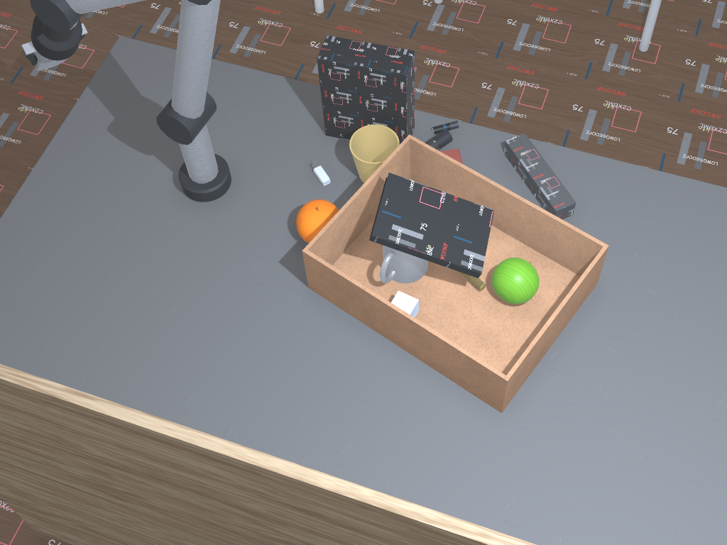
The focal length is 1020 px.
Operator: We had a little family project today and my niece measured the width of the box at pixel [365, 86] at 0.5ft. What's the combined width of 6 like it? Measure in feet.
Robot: 3ft.
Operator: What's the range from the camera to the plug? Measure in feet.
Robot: Approx. 5.6ft.
